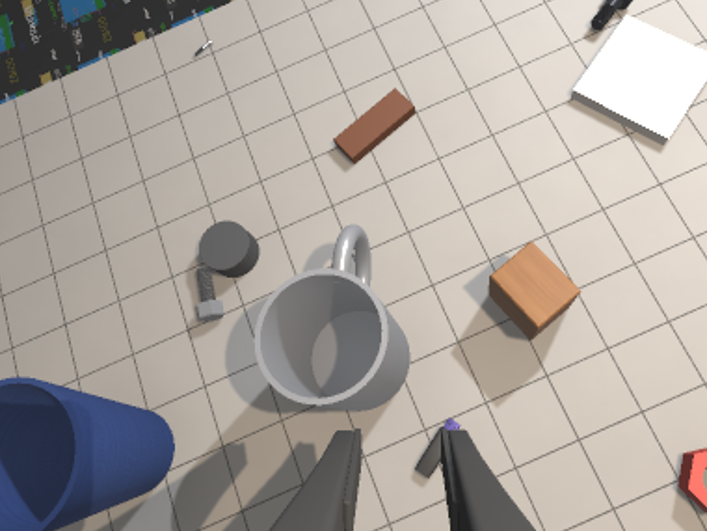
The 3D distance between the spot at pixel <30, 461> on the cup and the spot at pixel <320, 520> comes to 0.289 metres.
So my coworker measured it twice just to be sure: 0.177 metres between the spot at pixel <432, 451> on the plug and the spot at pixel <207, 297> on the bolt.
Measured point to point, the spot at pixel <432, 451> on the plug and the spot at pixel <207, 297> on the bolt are 0.177 metres apart.
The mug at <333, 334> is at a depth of 0.364 metres.
